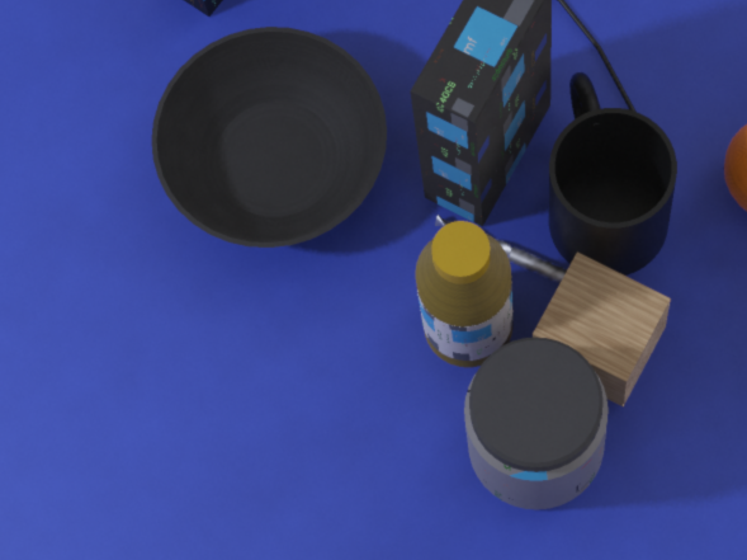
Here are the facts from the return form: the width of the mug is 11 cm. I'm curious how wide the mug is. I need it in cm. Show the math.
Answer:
Real size = 11.0 cm (as stated)
No estimate is needed, so the answer is 11.0 cm.
